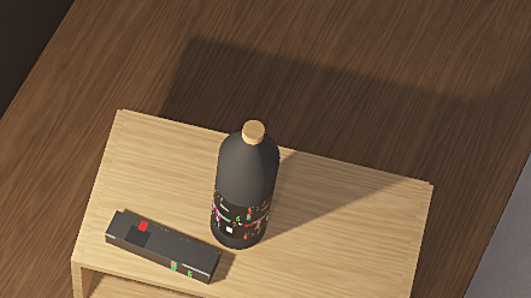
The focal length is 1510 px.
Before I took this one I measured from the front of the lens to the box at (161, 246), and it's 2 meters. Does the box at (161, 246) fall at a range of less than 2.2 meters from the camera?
Yep
